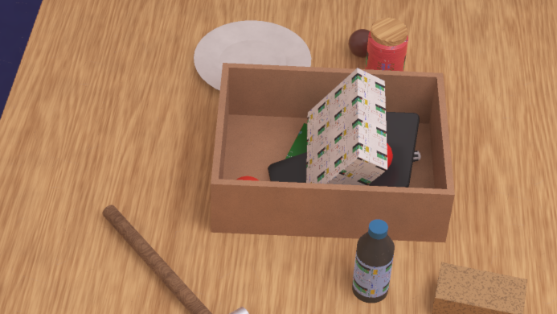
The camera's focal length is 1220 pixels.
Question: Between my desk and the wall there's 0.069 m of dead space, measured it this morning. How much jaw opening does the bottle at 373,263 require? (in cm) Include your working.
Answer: Distance from the camera ≈ 192.9 cm
Edges: (356, 259), (391, 263)
Size in the image = √((391 - 356)² + (263 - 259)²) = 35 px
True size = distance from the camera · size in the image / focal length = 192.9 · 35 / 1220 = 5.5 cm
